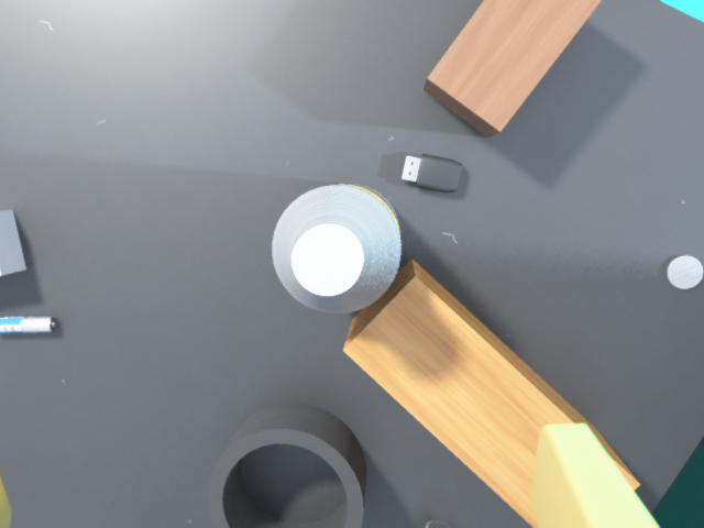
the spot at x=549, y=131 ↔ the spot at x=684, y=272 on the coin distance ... 12 cm.
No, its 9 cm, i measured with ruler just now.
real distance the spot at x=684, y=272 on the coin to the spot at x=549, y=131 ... 9 cm.
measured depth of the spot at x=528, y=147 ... 32 cm.
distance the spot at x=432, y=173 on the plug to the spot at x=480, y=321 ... 8 cm.
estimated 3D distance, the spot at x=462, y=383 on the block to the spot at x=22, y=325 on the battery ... 23 cm.
